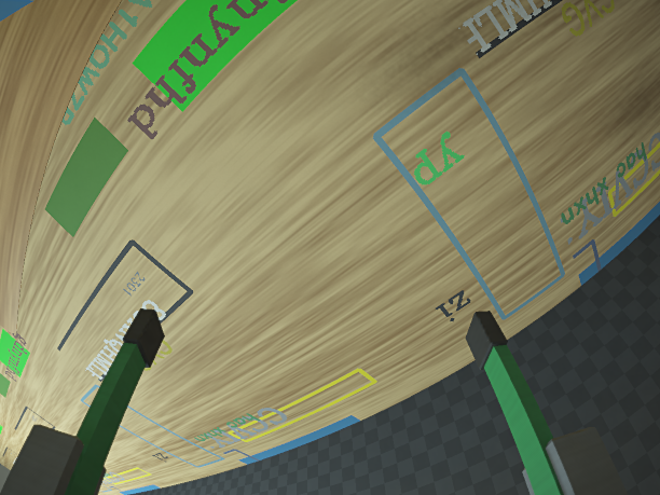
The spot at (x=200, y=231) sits 0.155 metres from the camera.
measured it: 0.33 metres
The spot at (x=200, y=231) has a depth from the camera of 0.33 metres.
